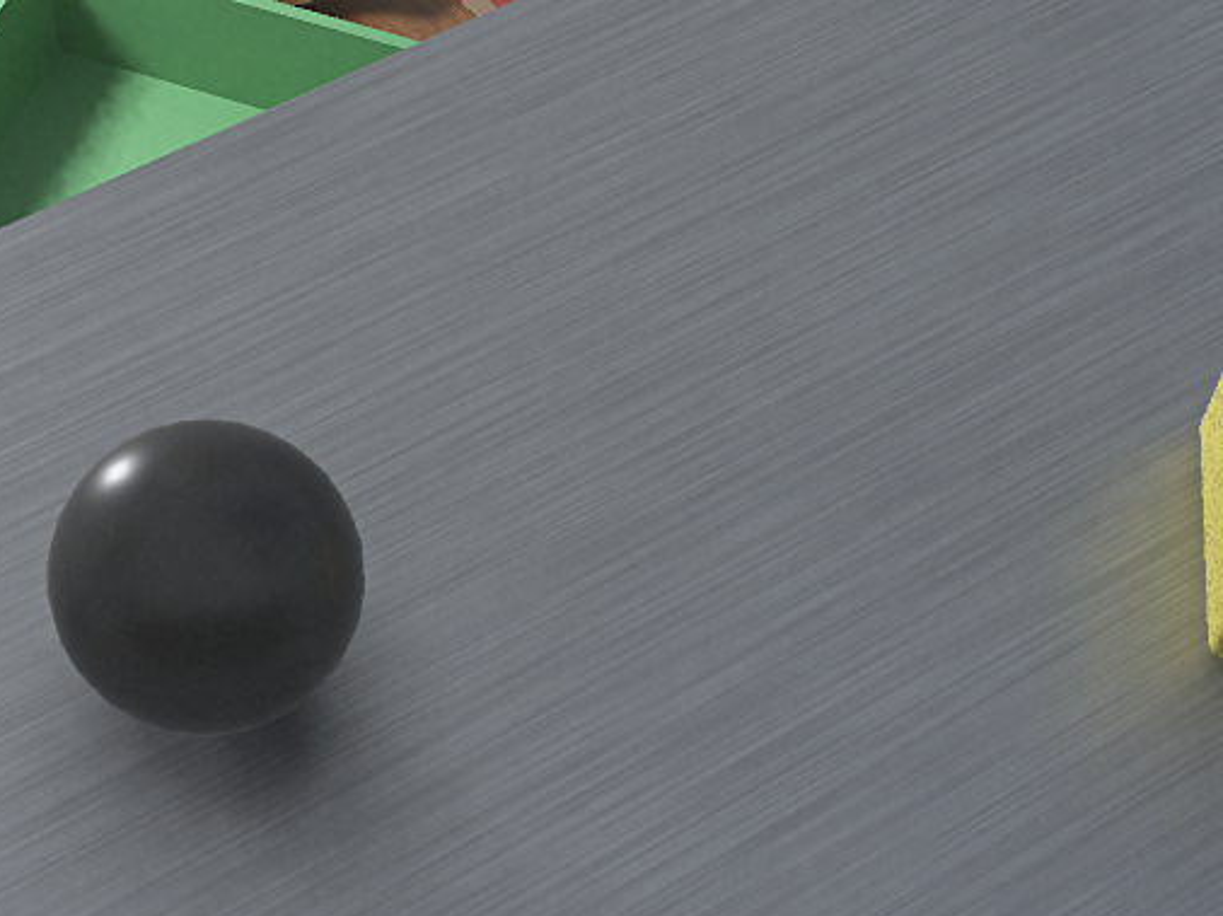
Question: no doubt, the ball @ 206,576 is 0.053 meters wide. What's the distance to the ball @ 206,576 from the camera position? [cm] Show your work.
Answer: True size ≈ 5.3 cm (given)
Edge pixels: (57, 527), (355, 627)
Size in pixels = sqrt((355 - 57)^2 + (627 - 527)^2) = 314 px
Focal length ≈ 2470 px
Depth = focal length * true size / size in pixels = 2470 * 5.3 / 314 = 41.7 cm
